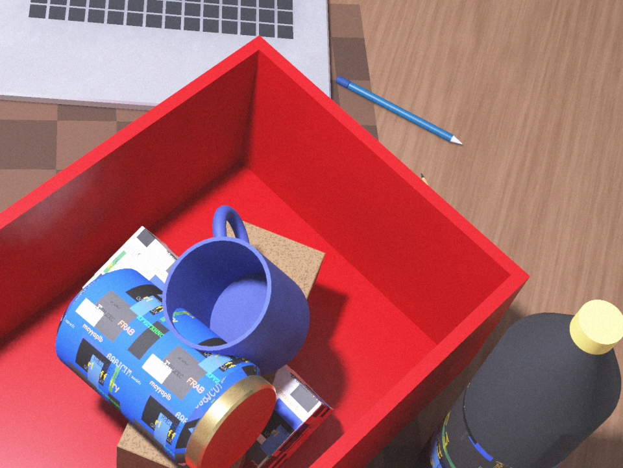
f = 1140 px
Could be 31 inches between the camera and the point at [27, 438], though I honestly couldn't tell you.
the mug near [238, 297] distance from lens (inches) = 35
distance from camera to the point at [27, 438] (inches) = 36
